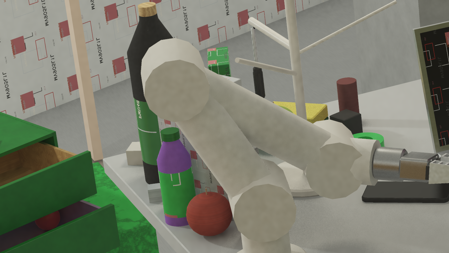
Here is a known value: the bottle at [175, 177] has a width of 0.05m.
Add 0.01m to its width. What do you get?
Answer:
0.06m.
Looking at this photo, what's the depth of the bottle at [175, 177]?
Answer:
About 2.46m.
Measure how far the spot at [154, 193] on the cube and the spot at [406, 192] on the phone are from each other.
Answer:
About 0.39m.
